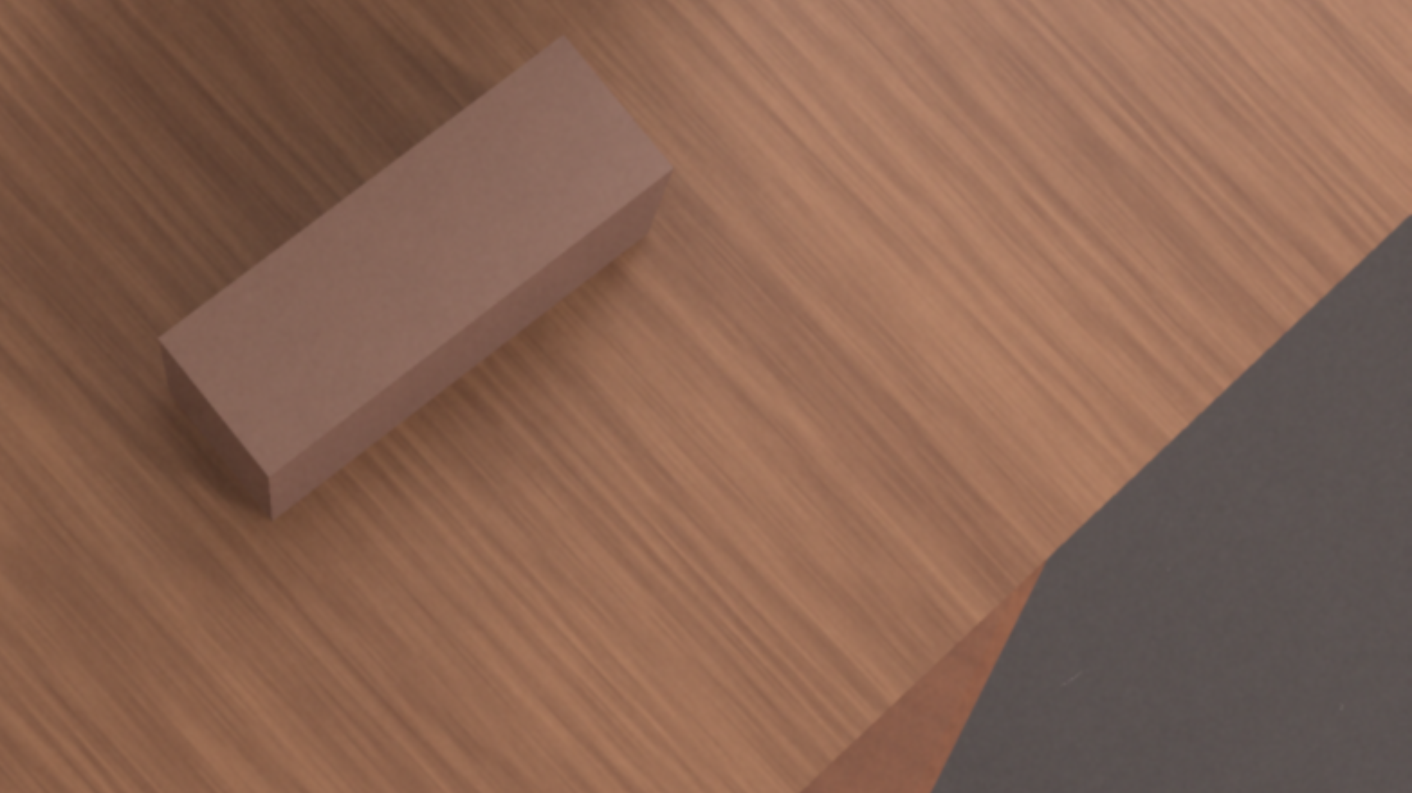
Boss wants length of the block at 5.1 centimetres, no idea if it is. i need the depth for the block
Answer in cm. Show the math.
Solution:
Real span: about 5.9 cm
Opposite edges: (206, 436), (627, 114)
Span in pixels = sqrt((627 - 206)^2 + (436 - 114)^2) = 530 px
Focal length: about 3120 px
Distance = focal length * real span / span in pixels = 3120 * 5.9 / 530 = 34.7 cm
